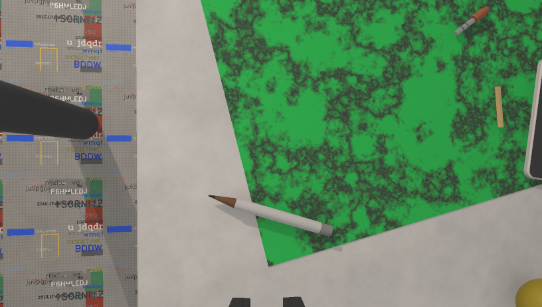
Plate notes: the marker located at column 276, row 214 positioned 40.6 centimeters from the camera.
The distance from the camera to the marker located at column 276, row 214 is 40.6 centimeters.
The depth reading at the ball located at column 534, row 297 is 42.5 centimeters.
